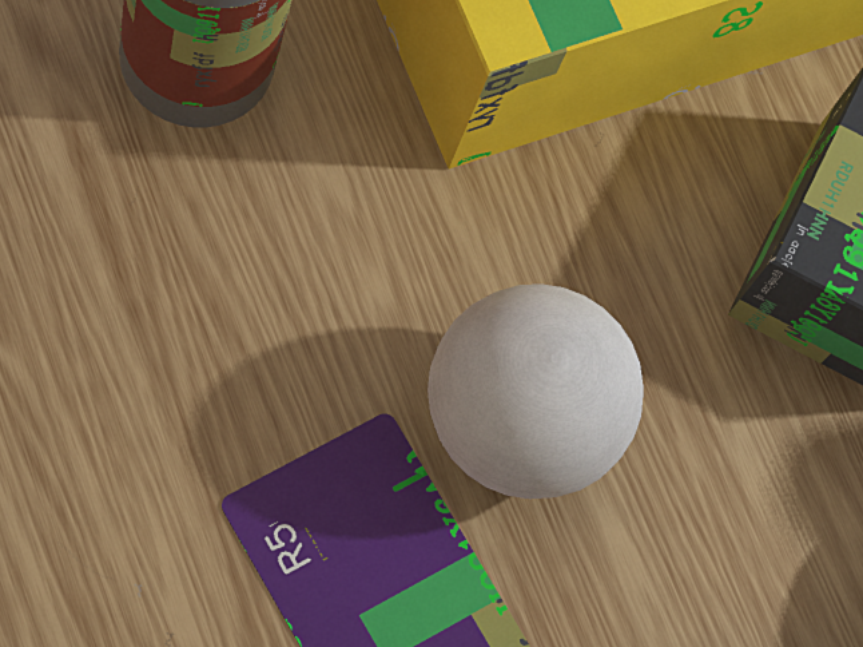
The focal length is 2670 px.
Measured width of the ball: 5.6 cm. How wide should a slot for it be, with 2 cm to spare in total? 7.6 cm
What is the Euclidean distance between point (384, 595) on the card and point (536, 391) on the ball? ~7.6 cm
